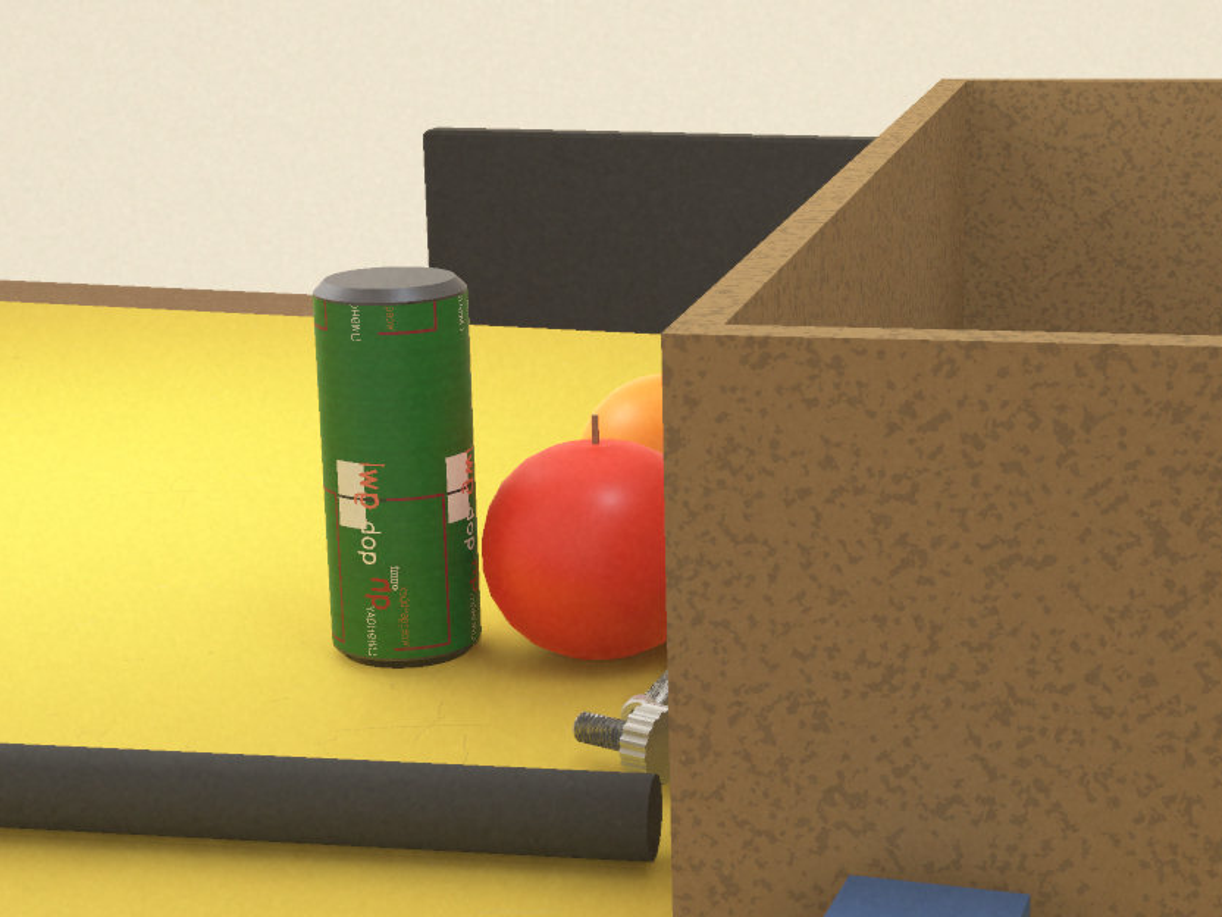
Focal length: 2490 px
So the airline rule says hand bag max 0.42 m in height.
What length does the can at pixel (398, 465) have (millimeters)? 138 millimetres end to end.
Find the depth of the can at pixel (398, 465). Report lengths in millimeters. Maybe 847 millimetres.
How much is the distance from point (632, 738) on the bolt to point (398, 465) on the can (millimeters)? 151 millimetres or so.
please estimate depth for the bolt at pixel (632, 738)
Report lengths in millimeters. Estimated at 751 millimetres.
